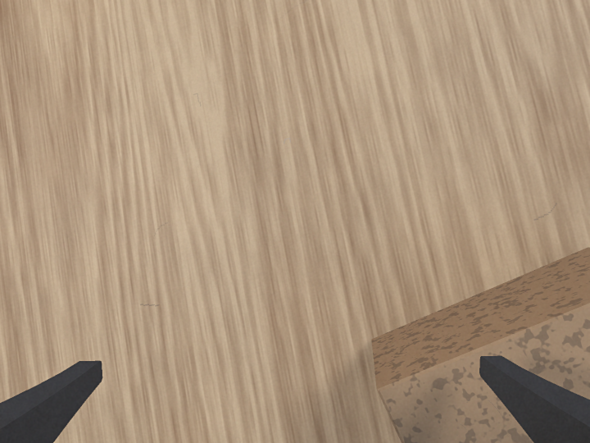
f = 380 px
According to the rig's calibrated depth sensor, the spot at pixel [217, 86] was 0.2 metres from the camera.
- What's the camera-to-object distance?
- 0.2 metres
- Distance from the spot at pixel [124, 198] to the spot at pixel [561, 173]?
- 0.214 metres
